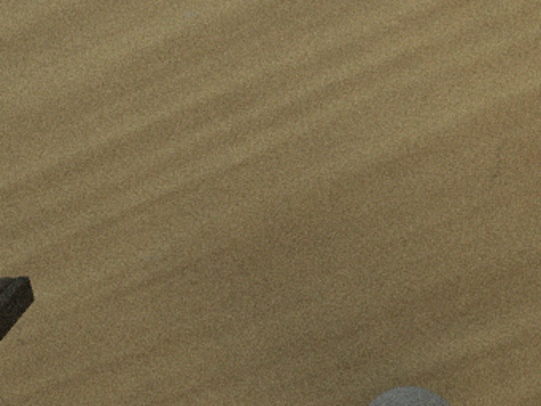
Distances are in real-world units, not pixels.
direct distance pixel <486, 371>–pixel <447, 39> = 6.8 cm
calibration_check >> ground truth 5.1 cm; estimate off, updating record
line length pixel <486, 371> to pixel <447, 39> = 5.1 cm
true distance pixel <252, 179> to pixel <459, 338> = 4.1 cm
